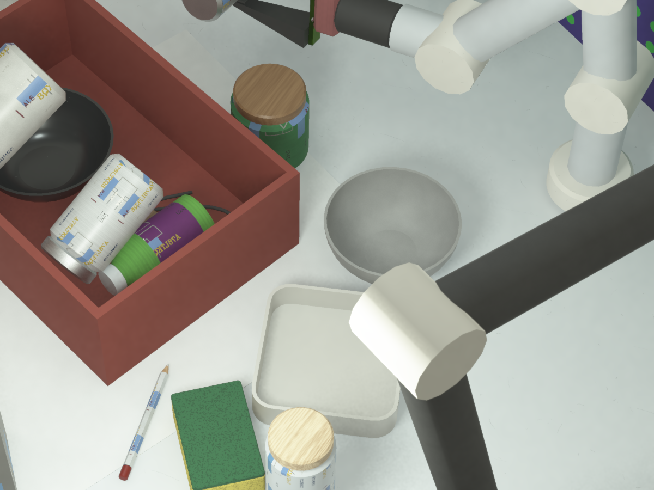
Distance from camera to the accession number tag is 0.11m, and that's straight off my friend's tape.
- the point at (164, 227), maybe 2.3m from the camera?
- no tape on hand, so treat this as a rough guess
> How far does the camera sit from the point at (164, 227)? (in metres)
about 1.77m
